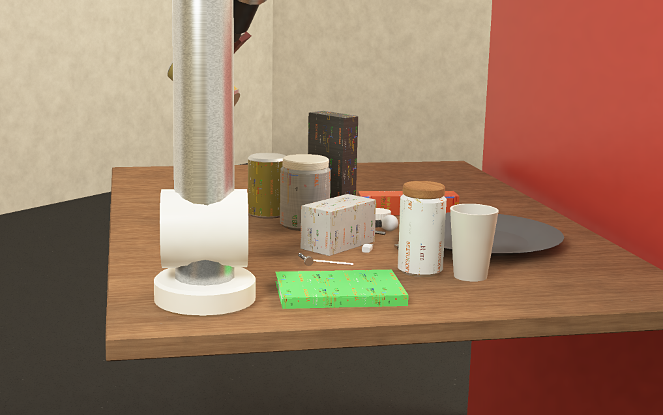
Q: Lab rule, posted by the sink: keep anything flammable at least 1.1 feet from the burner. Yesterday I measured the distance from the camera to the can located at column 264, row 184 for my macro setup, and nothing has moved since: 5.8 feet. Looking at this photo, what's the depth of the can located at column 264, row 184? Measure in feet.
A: No need to estimate: it's 5.8 feet.
